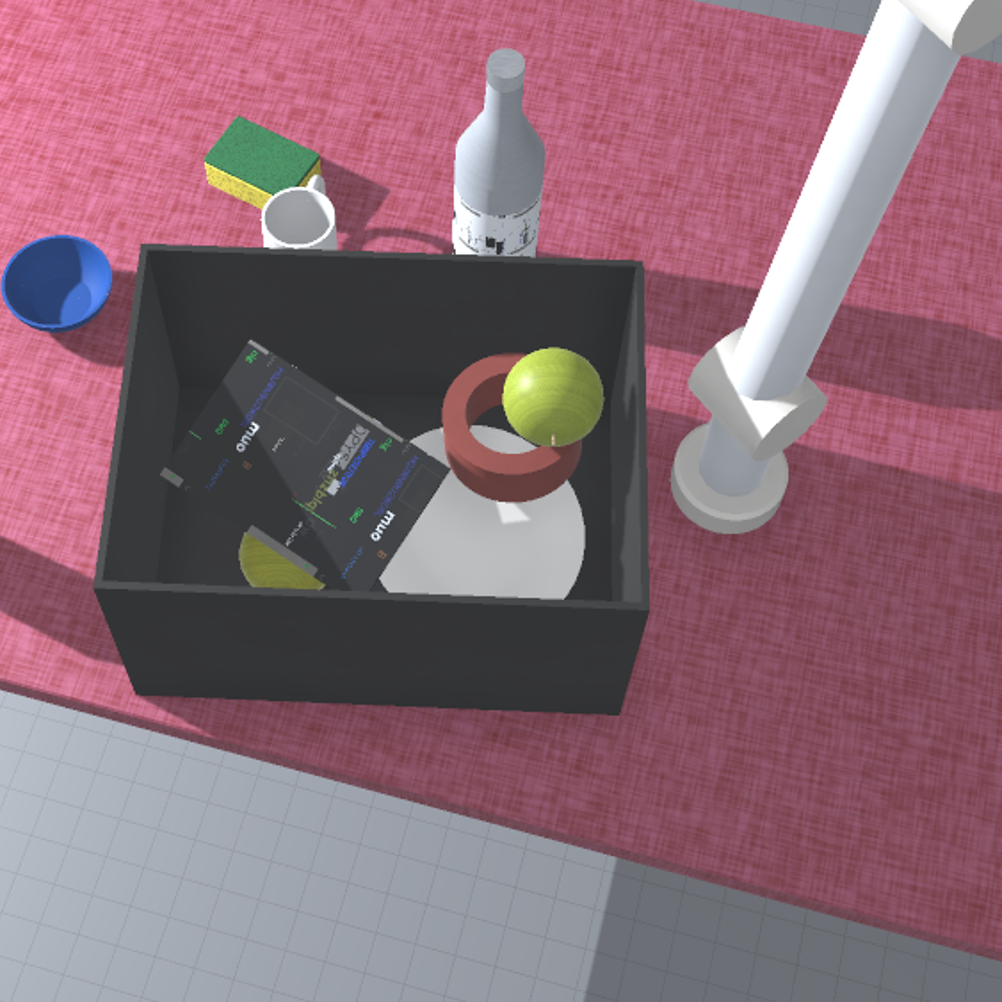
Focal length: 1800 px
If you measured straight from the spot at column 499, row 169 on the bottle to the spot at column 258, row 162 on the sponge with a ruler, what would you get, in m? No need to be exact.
0.3 m
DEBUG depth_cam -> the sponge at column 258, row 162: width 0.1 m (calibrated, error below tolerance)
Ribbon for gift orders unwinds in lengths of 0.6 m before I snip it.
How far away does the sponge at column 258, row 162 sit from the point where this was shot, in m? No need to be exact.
1.8 m
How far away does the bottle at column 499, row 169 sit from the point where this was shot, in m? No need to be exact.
1.6 m
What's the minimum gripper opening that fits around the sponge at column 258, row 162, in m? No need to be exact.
0.1 m
